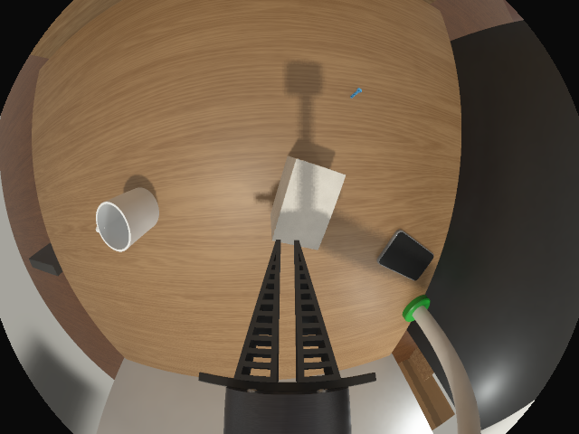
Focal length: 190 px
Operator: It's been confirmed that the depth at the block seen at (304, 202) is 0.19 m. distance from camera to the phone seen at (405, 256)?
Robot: ~0.332 m
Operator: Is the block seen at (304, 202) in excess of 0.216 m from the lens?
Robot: no
